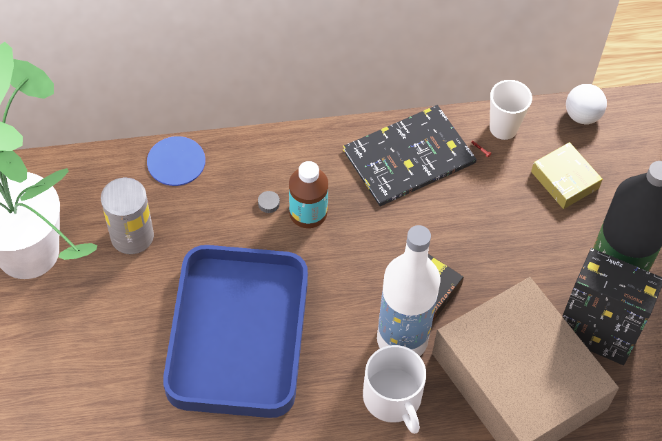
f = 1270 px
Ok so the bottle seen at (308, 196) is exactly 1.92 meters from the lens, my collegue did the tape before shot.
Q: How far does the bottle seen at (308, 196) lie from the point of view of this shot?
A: 1.92 meters.
